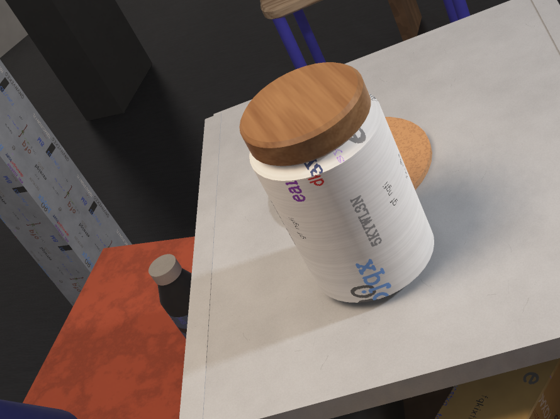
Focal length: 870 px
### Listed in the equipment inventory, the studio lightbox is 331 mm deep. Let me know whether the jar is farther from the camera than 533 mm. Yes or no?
no

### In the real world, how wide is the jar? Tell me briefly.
About 67 mm across.

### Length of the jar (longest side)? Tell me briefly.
Looks like 125 mm.

